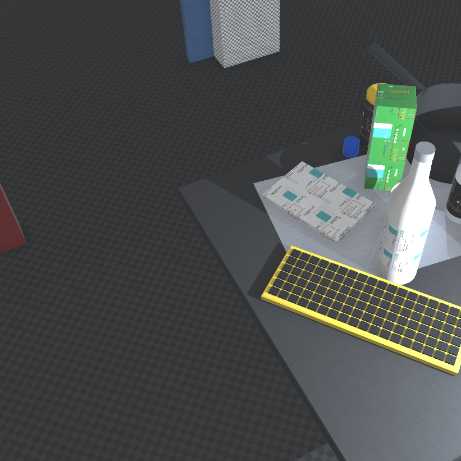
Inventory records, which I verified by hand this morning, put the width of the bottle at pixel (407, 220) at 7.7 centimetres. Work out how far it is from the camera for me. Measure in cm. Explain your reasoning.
Actual span = 7.7 cm (from the question)
Edge pixels: (388, 205), (431, 218)
Apparent span = sqrt((431 - 388)^2 + (218 - 205)^2) = 45 px
Focal length: about 630 px
Depth = focal length * actual span / apparent span = 630 * 7.7 / 45 = 107.8 cm
